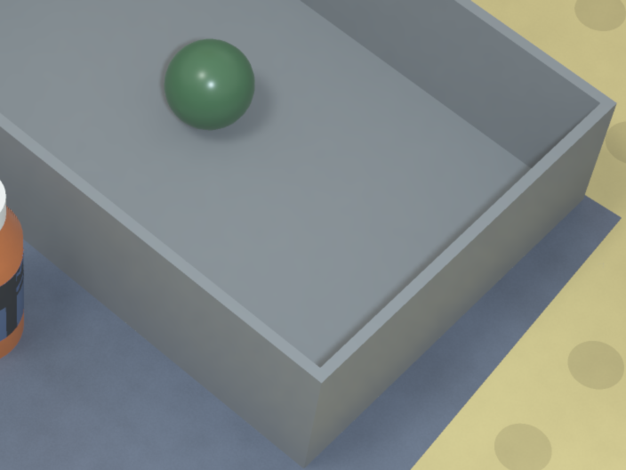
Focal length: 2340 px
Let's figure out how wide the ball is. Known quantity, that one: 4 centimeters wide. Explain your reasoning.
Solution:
Real span = 4.0 cm (as stated)
No estimate is needed, so the answer is 4.0 cm.
